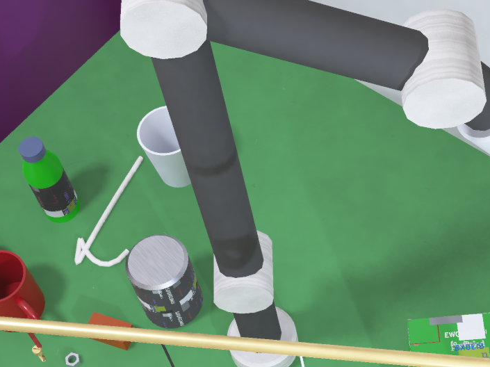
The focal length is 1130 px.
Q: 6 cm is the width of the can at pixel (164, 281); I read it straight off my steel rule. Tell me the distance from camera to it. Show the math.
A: Physical size ≈ 6.0 cm (as stated)
Edge pixels: (137, 294), (193, 268)
Apparent size = √((193 - 137)² + (294 - 268)²) = 62 px
Depth = focal length · physical size / apparent size = 1130 · 6.0 / 62 = 109.4 cm
